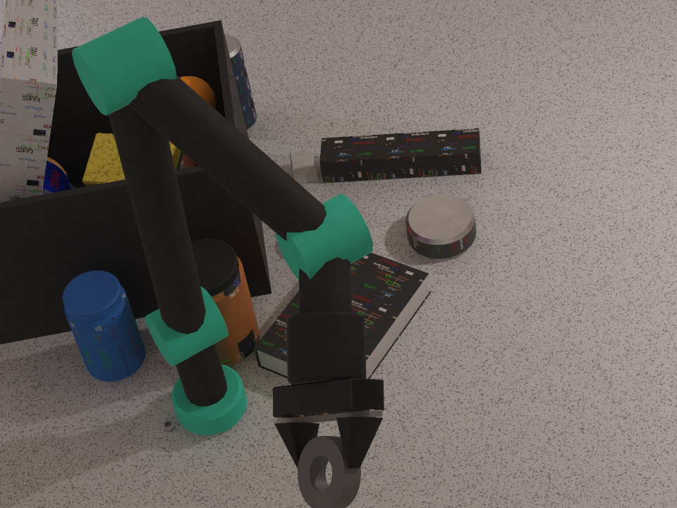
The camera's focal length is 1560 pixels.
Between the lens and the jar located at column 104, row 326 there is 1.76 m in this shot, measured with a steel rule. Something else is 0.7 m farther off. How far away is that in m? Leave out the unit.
2.46

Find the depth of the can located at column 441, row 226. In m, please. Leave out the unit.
1.89

